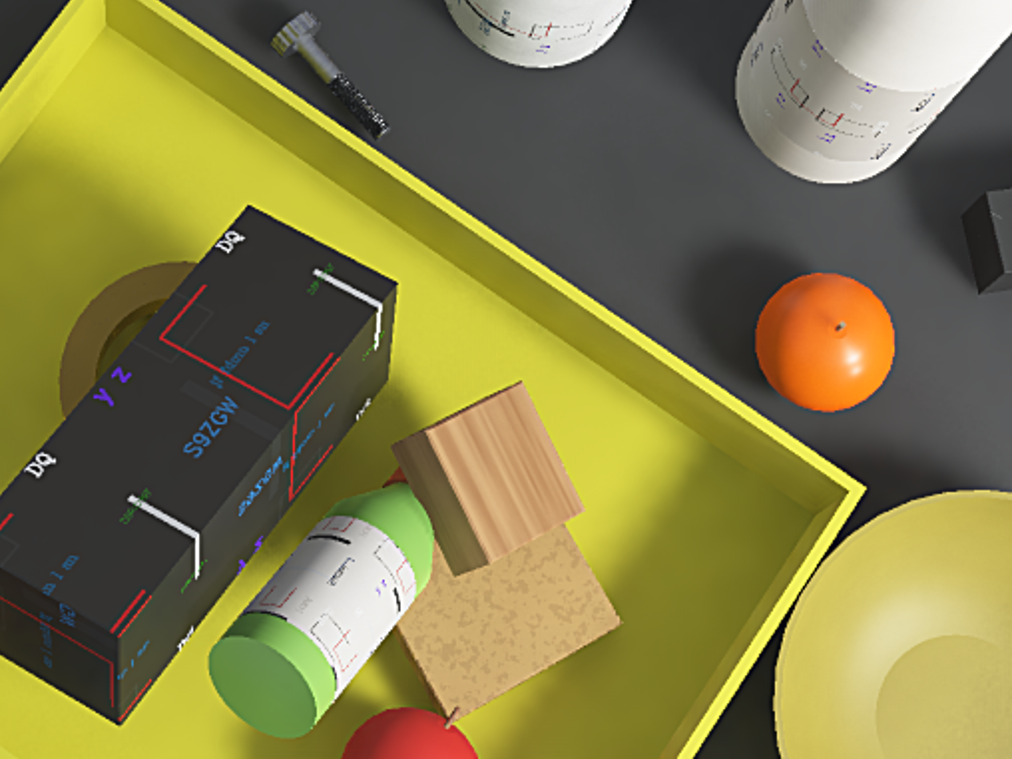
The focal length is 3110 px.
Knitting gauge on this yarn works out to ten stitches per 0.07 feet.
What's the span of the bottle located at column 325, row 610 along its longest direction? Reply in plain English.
Looks like 0.4 feet.
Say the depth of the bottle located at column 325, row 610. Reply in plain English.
Roughly 4.1 feet.
